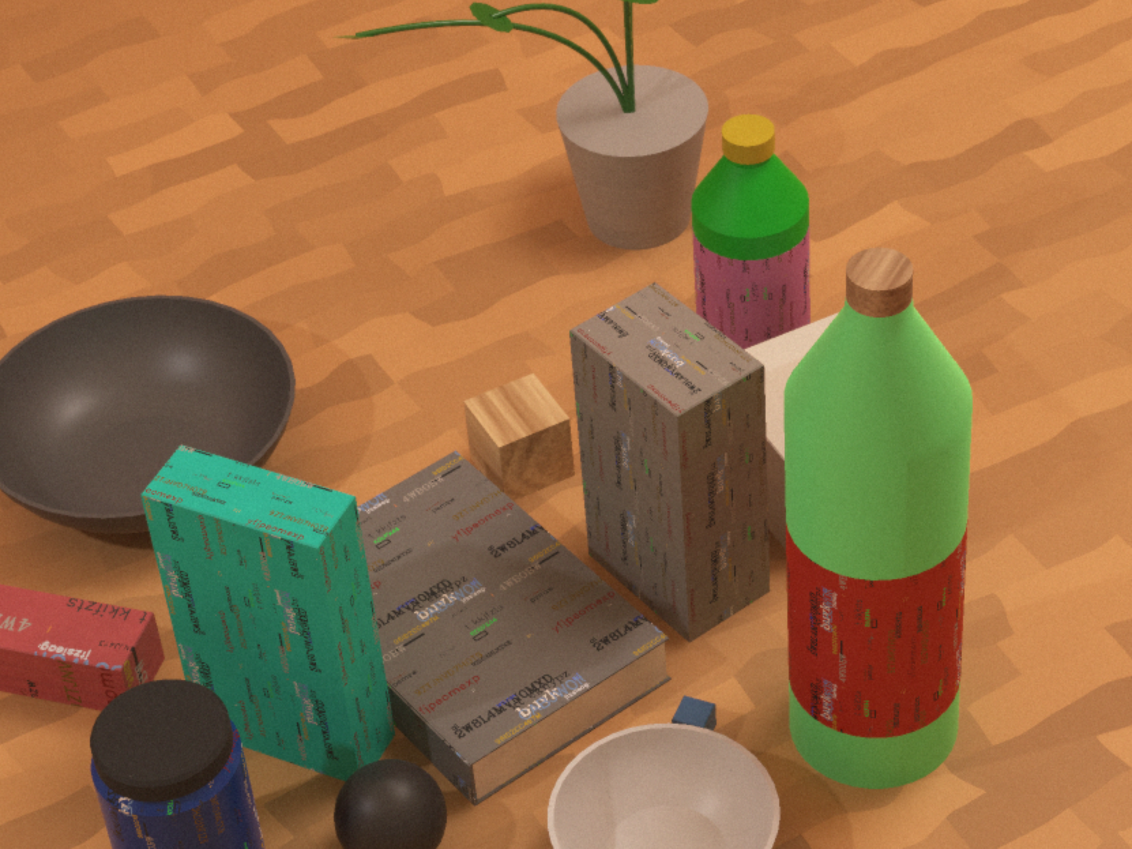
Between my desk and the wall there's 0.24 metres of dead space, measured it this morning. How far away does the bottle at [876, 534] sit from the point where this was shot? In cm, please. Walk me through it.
True size ≈ 8.5 cm
Edges: (786, 518), (966, 518)
Apparent size = 966 - 786 = 180 px
Focal length ≈ 2720 px
Depth = focal length × true size / apparent size = 2720 × 8.5 / 180 = 128.4 cm
